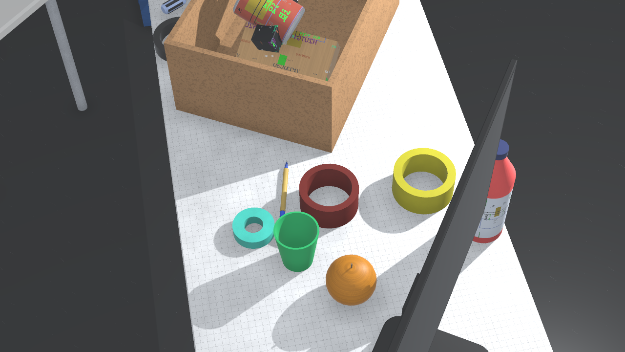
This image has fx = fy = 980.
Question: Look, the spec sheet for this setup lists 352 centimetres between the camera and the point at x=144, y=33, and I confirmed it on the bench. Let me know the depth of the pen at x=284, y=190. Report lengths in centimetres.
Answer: around 195 centimetres

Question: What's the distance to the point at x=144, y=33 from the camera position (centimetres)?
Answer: 352 centimetres

